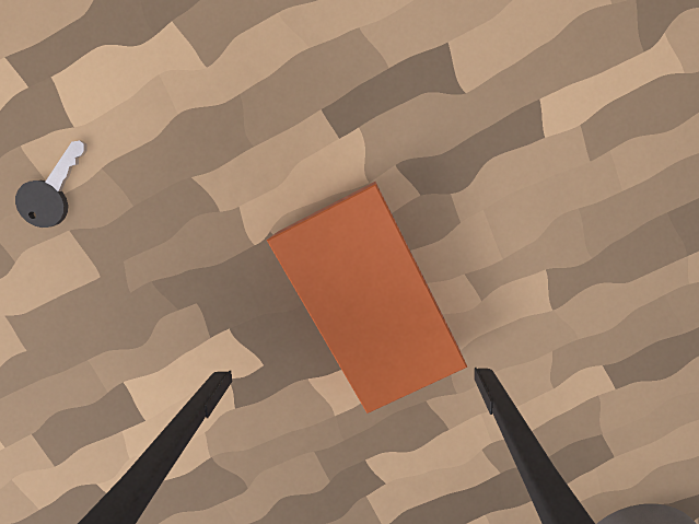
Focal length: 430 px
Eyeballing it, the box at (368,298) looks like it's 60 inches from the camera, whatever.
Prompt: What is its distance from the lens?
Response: 8.8 inches

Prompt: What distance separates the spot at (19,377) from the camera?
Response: 10.9 inches

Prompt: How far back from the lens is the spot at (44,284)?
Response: 10.3 inches

